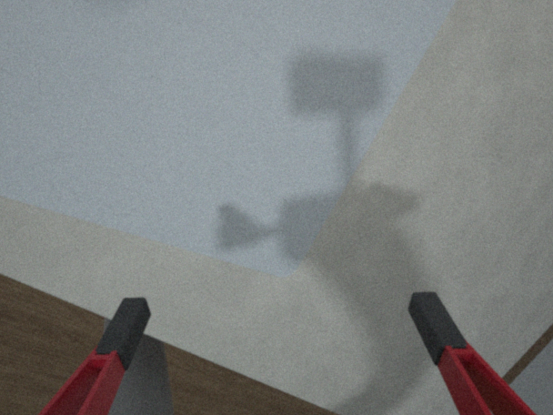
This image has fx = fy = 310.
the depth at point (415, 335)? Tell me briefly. 17.8 in, roughly.
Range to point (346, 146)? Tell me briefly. It's roughly 10.8 in from the lens.
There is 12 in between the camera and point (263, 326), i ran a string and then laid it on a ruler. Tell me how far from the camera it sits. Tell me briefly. I'll go with the given 12 in.
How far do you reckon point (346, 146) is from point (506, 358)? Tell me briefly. I get 25.2 in.
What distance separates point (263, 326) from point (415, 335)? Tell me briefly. It comes to 10 in.
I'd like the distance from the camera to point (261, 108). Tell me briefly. 8.7 in.
